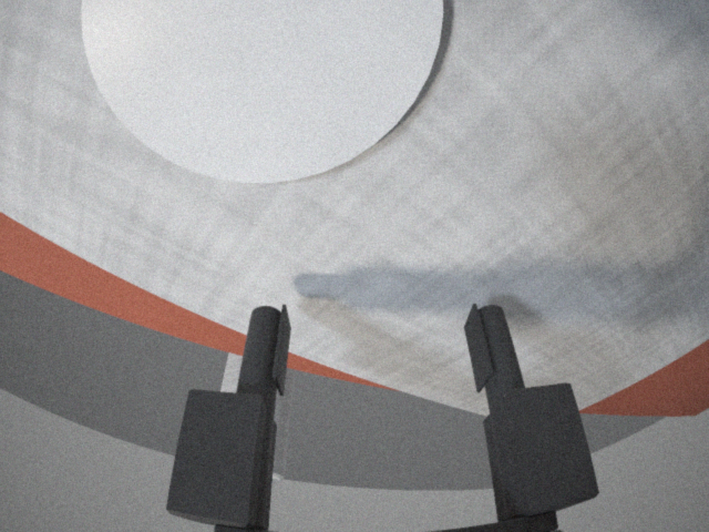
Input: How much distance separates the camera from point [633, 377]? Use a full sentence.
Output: Point [633, 377] is at a depth of 0.217 meters.
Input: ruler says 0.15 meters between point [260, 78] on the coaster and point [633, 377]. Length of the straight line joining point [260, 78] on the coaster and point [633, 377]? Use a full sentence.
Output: Point [260, 78] on the coaster and point [633, 377] are 0.15 meters apart.
